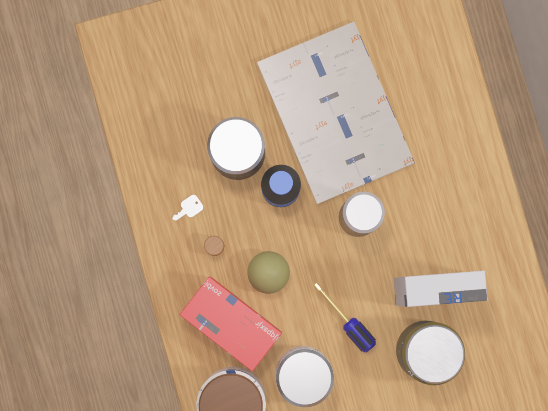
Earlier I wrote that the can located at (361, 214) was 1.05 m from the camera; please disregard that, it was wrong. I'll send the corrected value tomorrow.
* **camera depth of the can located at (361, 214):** 1.91 m
